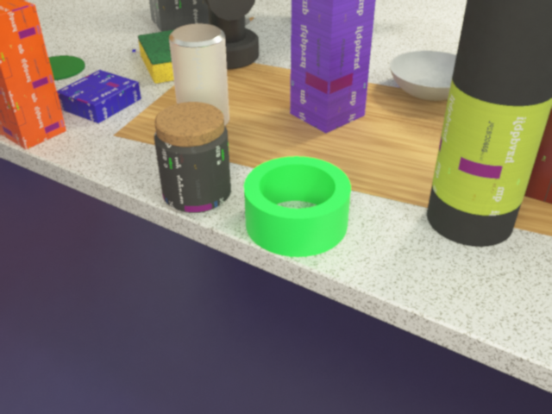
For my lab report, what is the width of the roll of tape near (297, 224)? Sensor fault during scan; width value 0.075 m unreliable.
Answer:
0.1 m.
